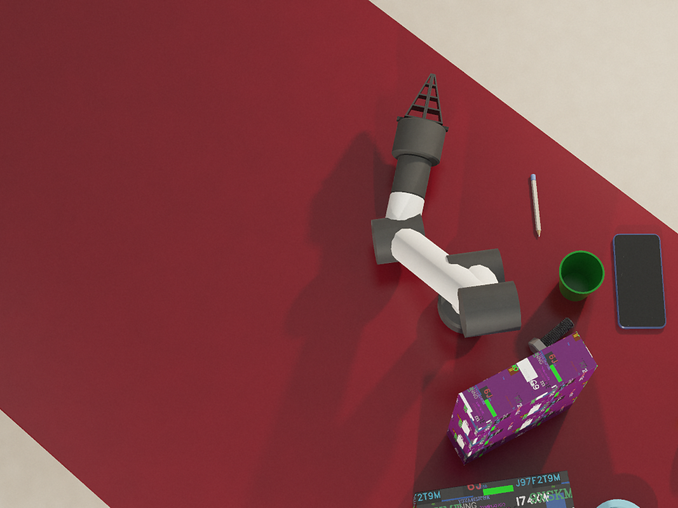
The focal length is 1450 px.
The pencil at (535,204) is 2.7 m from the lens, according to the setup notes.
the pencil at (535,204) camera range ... 2.7 m
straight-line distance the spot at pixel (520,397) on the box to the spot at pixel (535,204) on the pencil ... 0.54 m
